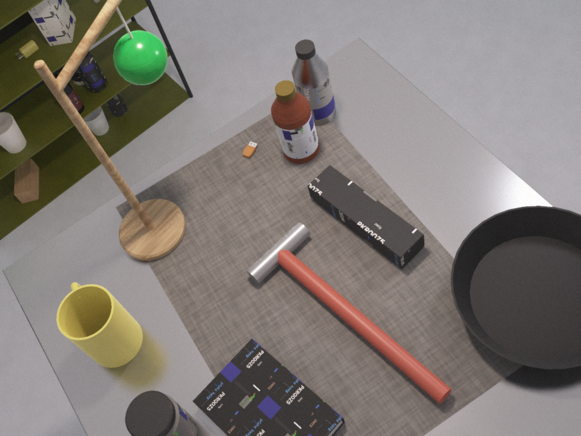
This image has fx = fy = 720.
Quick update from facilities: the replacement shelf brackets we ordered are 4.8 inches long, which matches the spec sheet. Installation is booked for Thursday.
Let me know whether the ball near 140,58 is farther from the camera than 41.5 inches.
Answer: No.
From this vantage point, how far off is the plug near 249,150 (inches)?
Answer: 47.4
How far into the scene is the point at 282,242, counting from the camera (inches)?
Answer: 42.5
